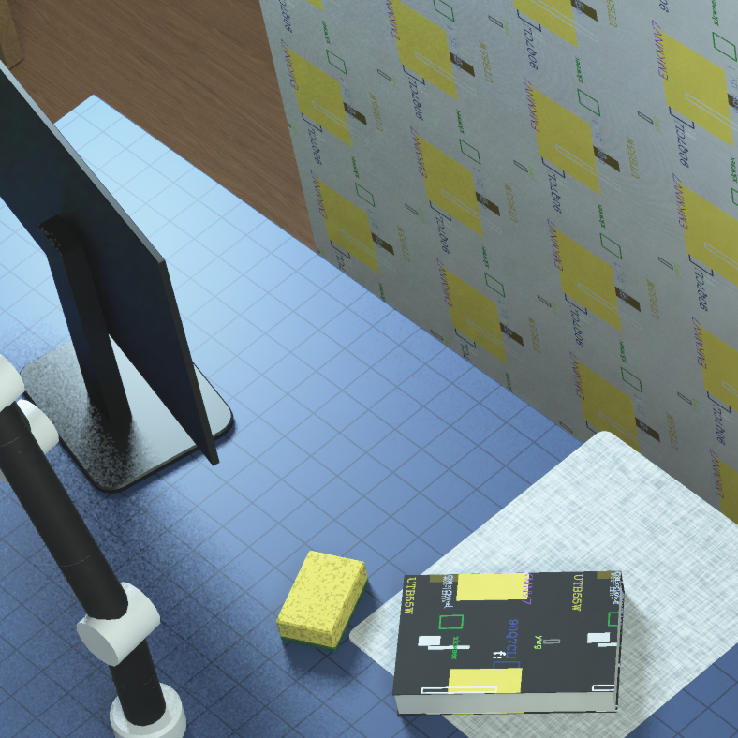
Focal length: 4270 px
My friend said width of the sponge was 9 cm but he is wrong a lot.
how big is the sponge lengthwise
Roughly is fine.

It's 10 cm long.

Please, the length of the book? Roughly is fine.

It's about 22 cm long.

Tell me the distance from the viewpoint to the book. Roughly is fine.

Somewhere near 426 cm.

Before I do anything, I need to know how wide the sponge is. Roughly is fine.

Somewhere near 7 cm.

